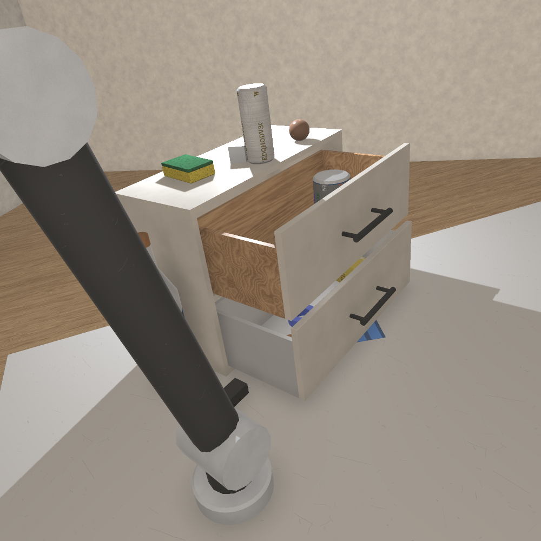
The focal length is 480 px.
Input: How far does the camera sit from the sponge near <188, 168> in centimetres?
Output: 82.5 cm
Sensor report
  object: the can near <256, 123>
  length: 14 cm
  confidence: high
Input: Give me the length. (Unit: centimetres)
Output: 14 cm
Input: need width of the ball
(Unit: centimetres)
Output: 4.2 cm
